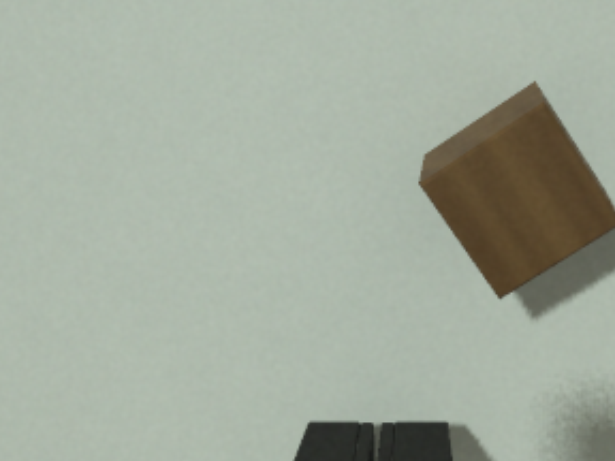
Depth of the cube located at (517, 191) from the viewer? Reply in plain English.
Its depth is about 12.6 centimeters.
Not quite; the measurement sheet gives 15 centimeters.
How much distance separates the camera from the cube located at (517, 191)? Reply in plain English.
Using the given value, 15 centimeters.
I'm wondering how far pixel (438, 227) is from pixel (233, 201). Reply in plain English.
3.6 centimeters
